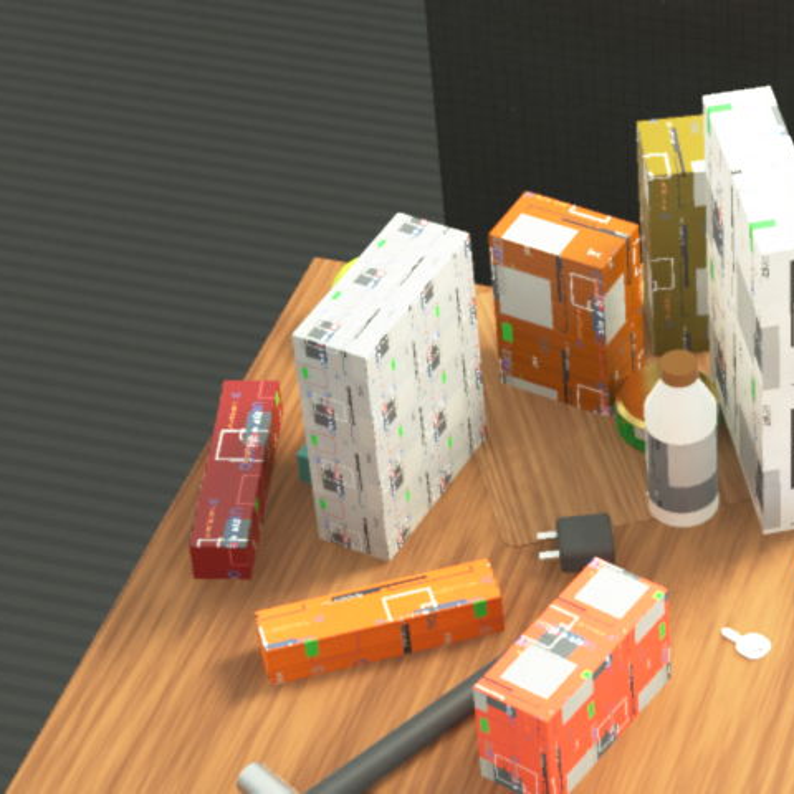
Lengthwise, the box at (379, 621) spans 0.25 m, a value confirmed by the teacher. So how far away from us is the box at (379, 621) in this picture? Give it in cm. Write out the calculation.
Physical span ≈ 25.0 cm (as stated)
Endpoints: (260, 649), (498, 593)
Span in the image = √((498 − 260)² + (649 − 593)²) = 244 px
Focal length ≈ 3300 px
Distance from the camera = focal length × physical span ÷ span in the image = 3300 × 25.0 ÷ 244 = 338.1 cm
